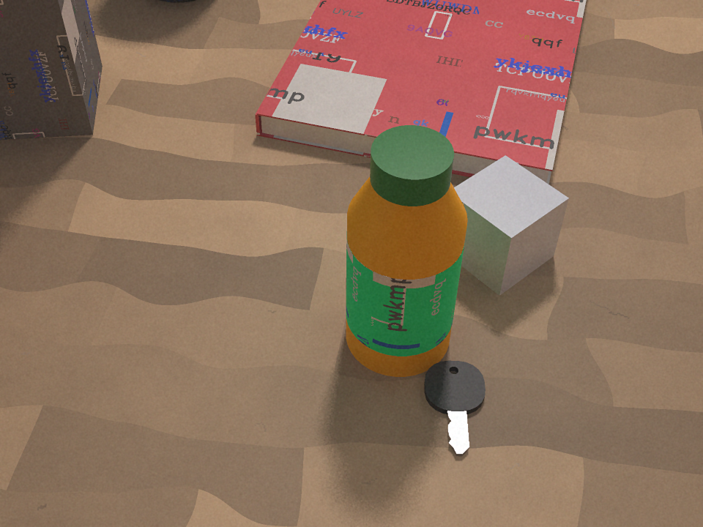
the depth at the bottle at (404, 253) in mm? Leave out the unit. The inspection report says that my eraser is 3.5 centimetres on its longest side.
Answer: 329
